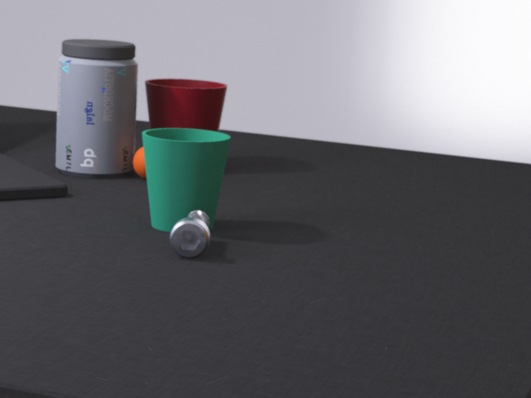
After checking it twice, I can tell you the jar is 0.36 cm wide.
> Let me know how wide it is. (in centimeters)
That 0.36 cm doesn't fit this picture. I'd estimate 8 cm.
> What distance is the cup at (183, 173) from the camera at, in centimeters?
107.3 cm.
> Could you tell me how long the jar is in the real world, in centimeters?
14.1 cm.
